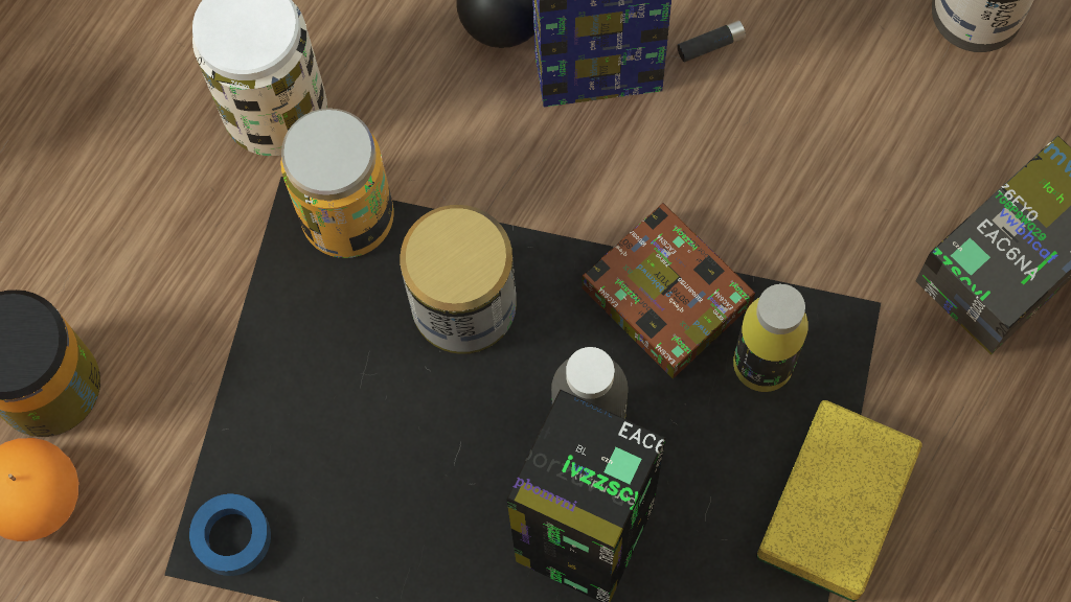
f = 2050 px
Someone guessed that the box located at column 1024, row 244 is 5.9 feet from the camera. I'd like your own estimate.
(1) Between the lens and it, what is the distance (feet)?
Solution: 4.6
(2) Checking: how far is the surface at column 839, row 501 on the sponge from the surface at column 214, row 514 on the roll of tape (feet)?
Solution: 1.4
